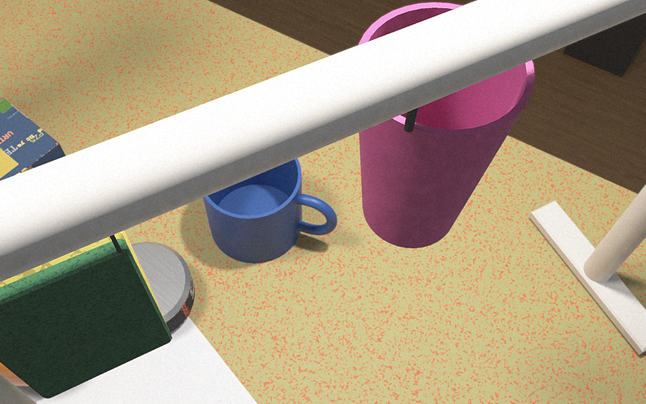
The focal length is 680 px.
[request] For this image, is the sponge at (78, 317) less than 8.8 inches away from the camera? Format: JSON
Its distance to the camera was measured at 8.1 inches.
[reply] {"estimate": true}
